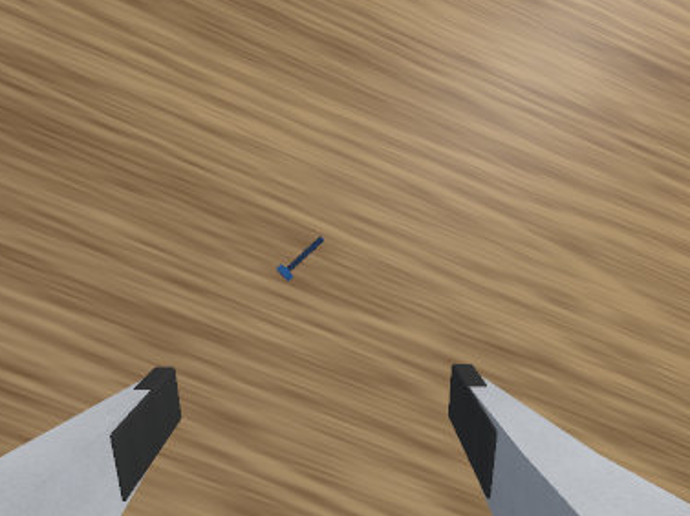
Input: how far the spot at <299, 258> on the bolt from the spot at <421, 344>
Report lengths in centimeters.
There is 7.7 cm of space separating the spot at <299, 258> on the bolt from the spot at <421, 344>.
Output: 7.7 cm
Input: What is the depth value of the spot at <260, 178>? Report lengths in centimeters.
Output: The camera is 20.1 cm from the spot at <260, 178>.
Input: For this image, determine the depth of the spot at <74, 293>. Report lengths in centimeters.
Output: That's 17.4 cm.
